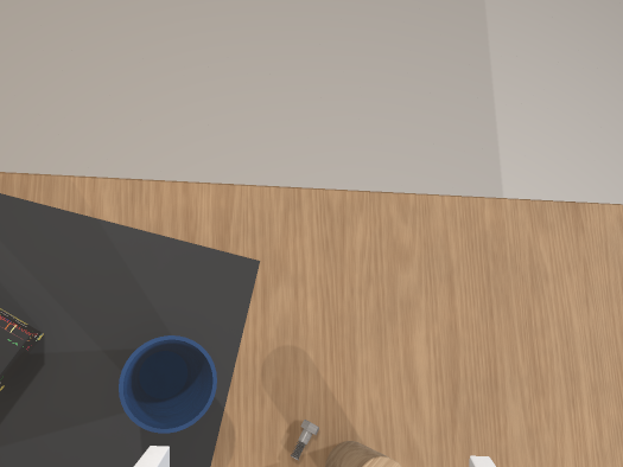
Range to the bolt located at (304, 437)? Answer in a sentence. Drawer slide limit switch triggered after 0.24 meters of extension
The camera is 0.528 meters from the bolt located at (304, 437).
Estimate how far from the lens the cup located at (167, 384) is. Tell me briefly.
0.509 meters.
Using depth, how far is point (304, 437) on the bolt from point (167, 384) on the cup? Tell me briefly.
Approximately 0.137 meters.
